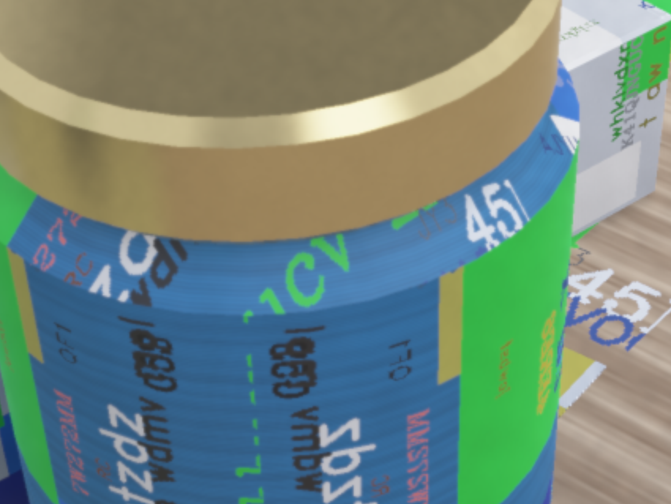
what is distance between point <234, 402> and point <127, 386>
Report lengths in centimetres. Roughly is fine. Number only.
1
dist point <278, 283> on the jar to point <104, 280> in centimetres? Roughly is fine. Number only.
2
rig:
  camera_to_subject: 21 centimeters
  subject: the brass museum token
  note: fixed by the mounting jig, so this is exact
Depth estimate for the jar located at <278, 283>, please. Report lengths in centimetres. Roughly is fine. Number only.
17
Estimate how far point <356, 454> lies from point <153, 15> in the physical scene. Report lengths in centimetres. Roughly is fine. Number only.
5
